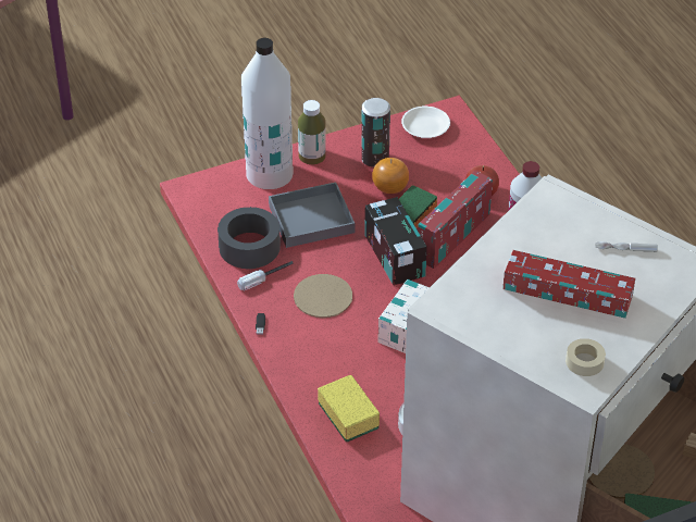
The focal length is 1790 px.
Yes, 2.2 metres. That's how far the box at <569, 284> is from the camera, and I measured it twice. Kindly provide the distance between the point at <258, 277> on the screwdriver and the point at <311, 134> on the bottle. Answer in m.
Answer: 0.3 metres
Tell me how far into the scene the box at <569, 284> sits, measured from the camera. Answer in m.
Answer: 2.2 metres
